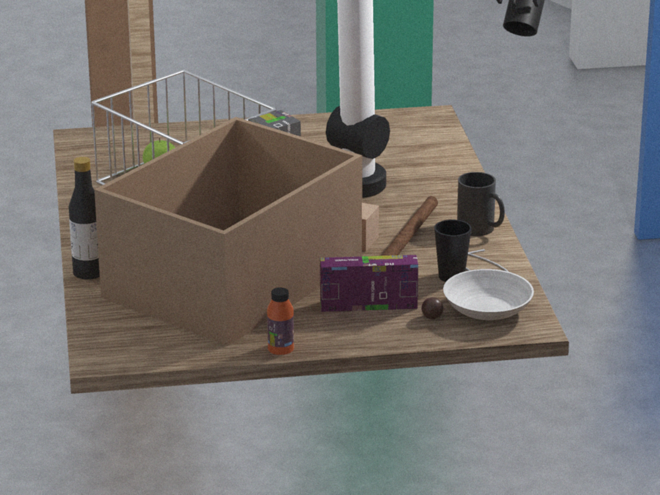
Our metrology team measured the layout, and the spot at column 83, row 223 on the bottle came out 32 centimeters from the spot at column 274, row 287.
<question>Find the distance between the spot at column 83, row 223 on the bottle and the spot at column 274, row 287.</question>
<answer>Straight line: 32 centimeters.</answer>
